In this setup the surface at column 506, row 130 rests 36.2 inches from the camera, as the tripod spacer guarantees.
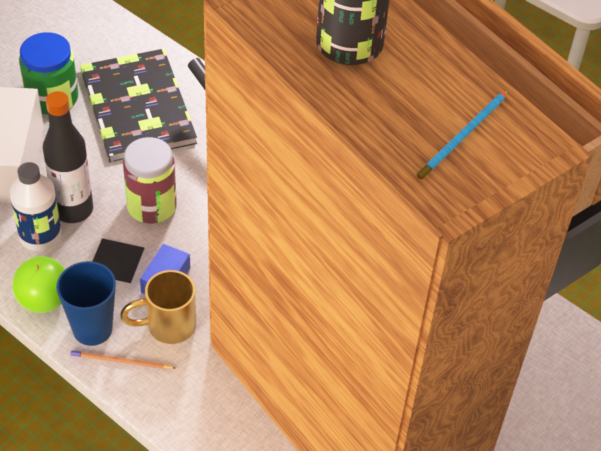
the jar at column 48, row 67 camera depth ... 58.8 inches.
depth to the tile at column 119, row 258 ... 56.1 inches.
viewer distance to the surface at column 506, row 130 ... 36.2 inches.
